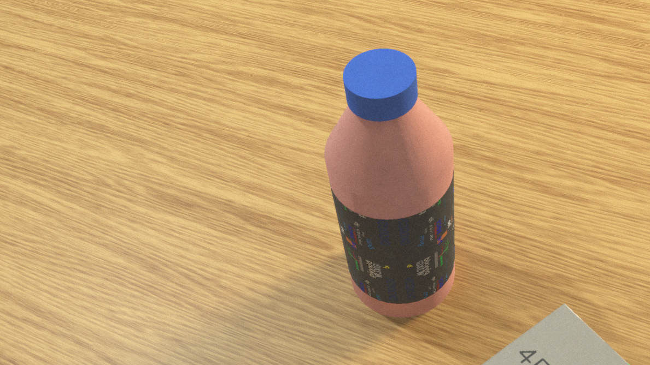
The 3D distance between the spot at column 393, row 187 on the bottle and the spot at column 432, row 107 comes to 0.192 m.
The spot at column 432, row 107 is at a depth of 0.484 m.
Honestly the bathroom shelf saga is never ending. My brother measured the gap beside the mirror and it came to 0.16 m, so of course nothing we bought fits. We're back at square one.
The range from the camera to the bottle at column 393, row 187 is 0.305 m.
